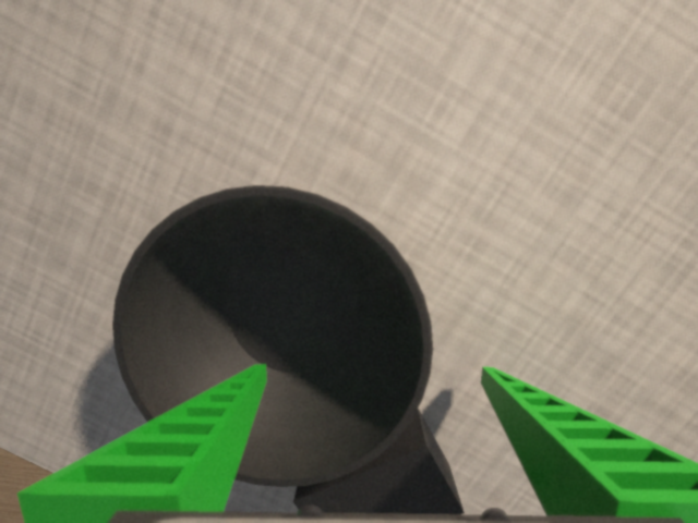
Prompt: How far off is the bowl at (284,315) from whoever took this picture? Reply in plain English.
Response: I'd say 0.145 m.

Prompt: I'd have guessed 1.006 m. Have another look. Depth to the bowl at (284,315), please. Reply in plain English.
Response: It's about 0.145 m away.

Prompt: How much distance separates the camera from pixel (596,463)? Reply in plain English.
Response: It's roughly 0.079 m from the lens.

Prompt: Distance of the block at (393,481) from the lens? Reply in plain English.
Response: Close to 0.134 m.

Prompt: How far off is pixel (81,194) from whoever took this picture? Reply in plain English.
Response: Somewhere near 0.143 m.

